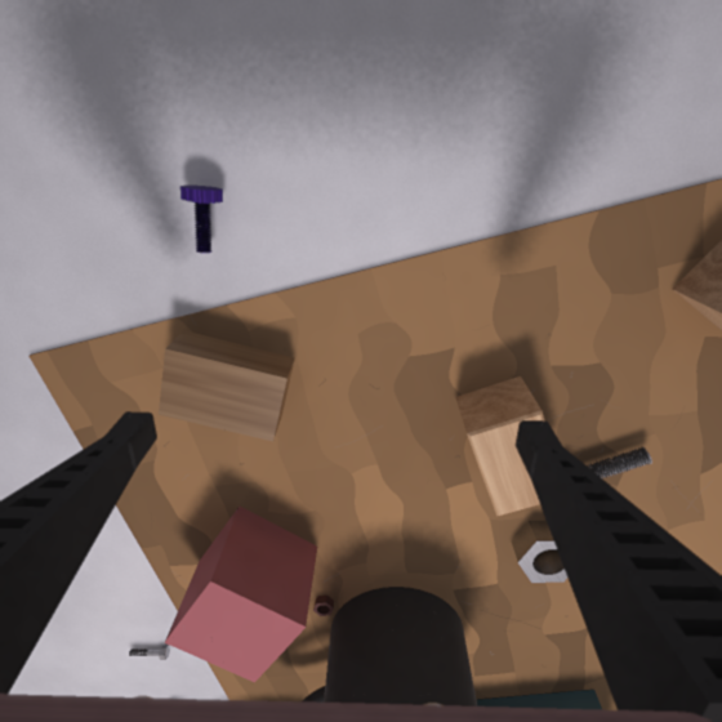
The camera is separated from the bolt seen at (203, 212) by 17 centimeters.
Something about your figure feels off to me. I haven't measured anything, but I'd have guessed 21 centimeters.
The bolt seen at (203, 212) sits 17 centimeters from the camera.
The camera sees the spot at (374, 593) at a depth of 25 centimeters.
